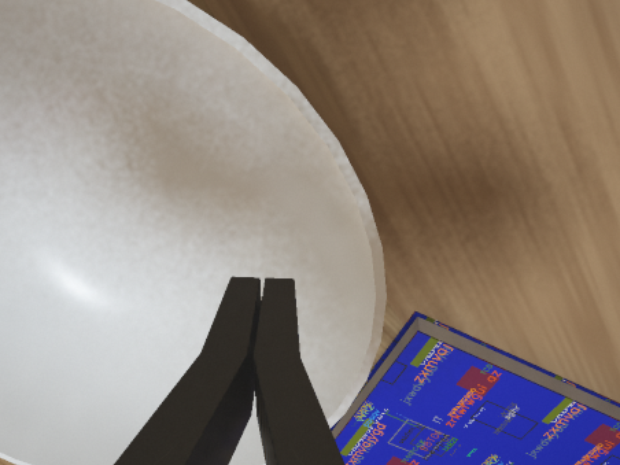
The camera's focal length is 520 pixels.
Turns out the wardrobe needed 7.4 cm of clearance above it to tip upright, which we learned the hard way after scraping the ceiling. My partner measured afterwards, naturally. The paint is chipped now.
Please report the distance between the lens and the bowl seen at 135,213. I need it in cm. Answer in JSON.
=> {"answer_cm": 20.5}
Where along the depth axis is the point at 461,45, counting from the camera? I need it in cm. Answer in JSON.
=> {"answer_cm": 16.8}
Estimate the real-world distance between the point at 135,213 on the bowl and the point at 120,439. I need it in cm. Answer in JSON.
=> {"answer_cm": 9}
